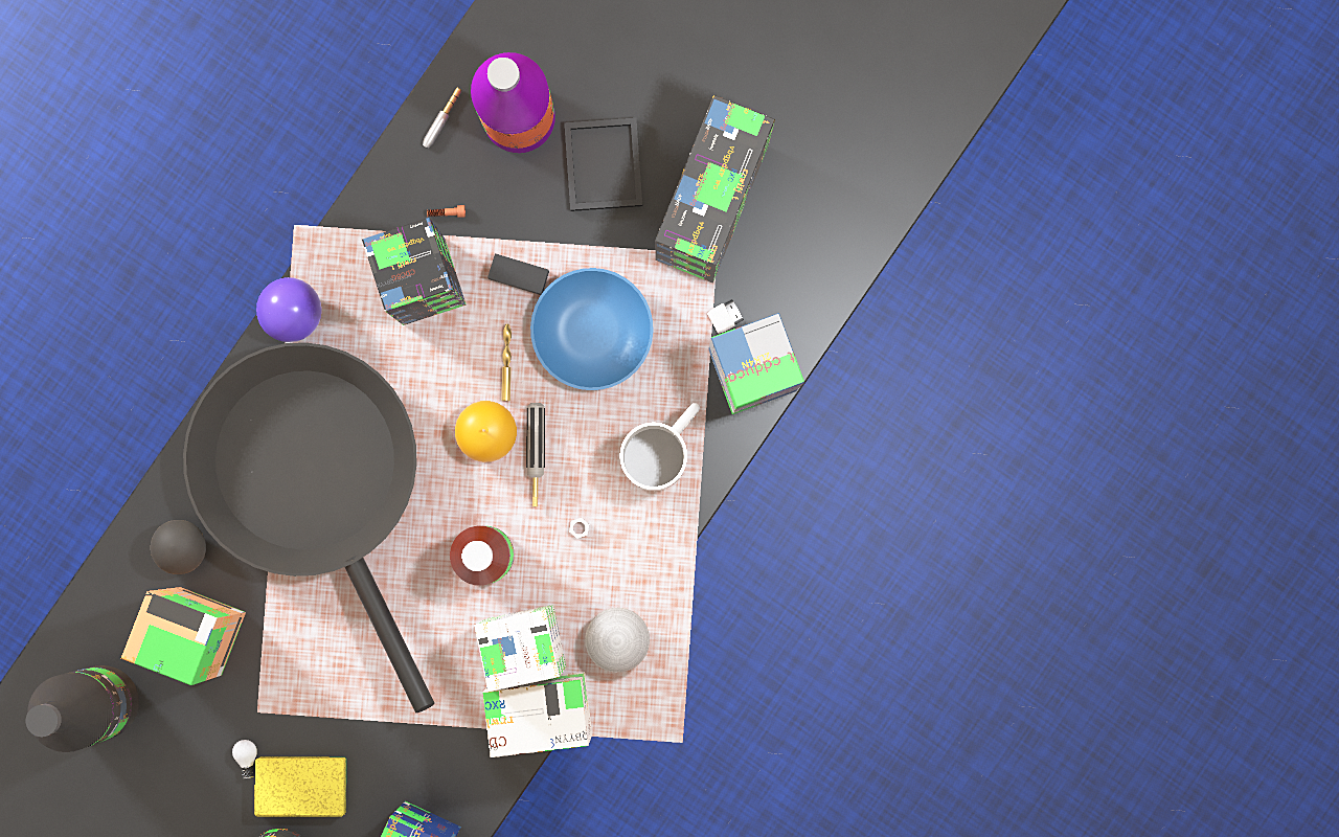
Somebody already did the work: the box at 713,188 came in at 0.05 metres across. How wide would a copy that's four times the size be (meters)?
0.2 metres.
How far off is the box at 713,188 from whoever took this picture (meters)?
2.16 metres.
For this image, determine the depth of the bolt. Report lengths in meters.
2.31 metres.
